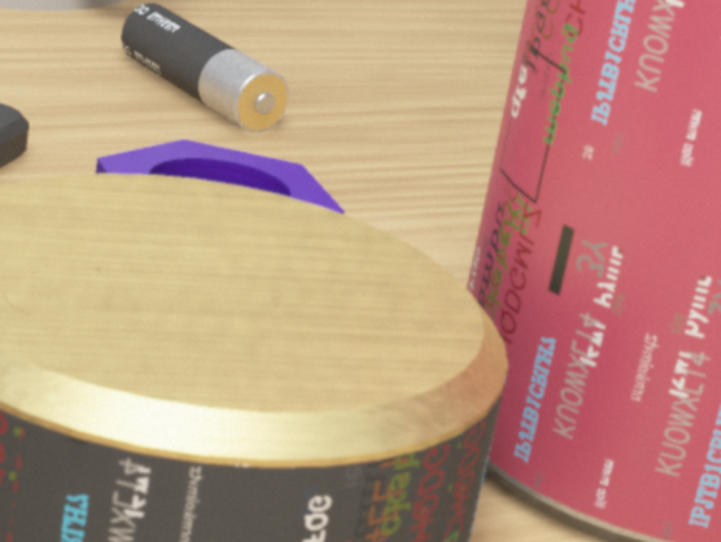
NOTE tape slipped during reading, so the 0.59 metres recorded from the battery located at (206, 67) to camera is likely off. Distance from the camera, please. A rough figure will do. approx. 0.44 metres
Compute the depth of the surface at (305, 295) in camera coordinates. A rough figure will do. approx. 0.27 metres
